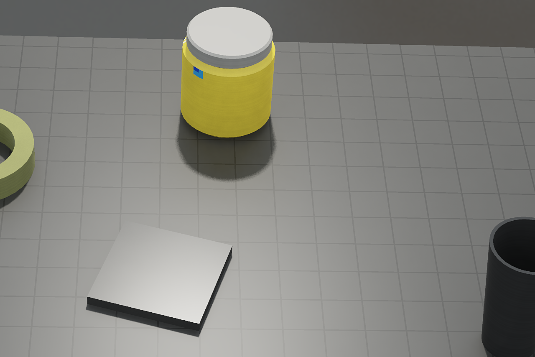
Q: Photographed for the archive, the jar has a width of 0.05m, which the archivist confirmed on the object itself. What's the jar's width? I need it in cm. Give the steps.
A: Actual span ≈ 5.0 cm (from the question)
So the width is 5.0 cm.
